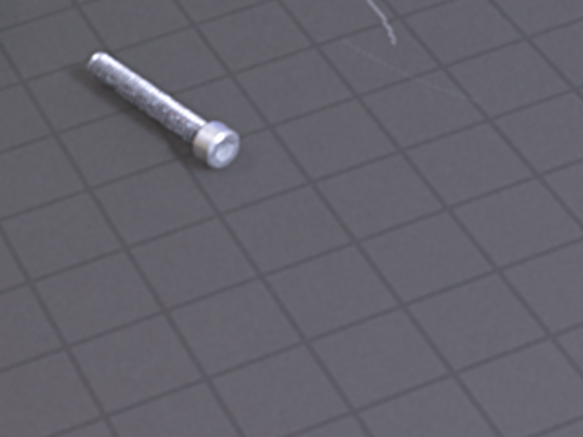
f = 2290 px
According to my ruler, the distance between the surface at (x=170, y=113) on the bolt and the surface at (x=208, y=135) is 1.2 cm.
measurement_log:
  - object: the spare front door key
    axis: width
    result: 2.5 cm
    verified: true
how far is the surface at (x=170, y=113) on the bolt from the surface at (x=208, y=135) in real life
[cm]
1.2 cm.

